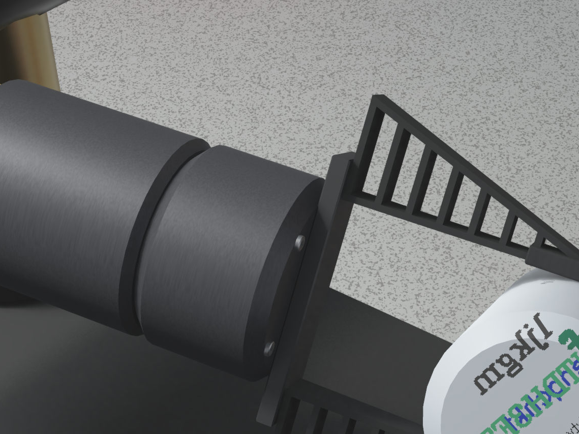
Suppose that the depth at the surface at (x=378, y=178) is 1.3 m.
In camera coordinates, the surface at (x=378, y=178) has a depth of 1.3 m.
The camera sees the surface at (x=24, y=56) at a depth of 0.422 m.
